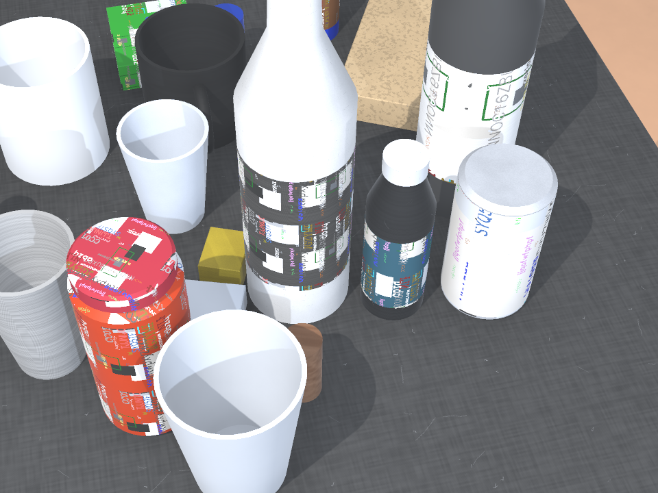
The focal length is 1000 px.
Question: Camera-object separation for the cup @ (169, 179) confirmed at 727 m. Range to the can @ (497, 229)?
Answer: 656 millimeters.

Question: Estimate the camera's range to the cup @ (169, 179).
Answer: About 727 millimeters, going by the photo. Is 727 m a typo?

